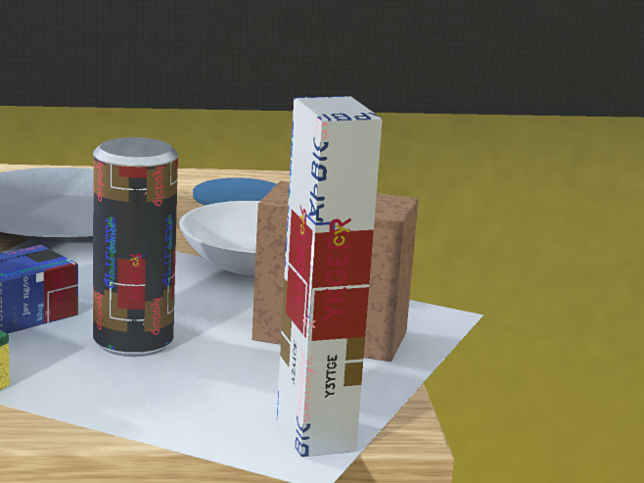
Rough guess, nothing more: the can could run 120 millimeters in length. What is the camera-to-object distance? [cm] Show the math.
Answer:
Real size ≈ 14.0 cm
Endpoints: (135, 137), (135, 356)
Apparent size = 356 − 137 = 219 px
Focal length ≈ 1440 px
Depth = focal length × real size / apparent size = 1440 × 14.0 / 219 = 92.1 cm
